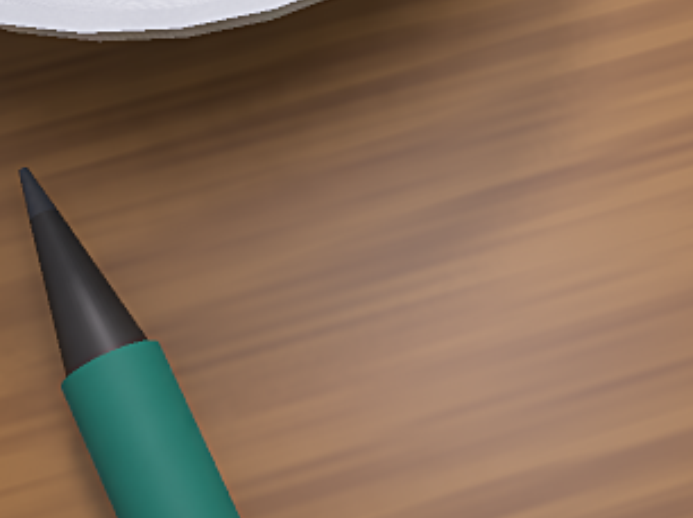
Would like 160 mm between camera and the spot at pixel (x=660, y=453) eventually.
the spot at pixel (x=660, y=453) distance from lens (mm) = 175
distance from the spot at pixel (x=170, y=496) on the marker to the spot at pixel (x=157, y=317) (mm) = 33
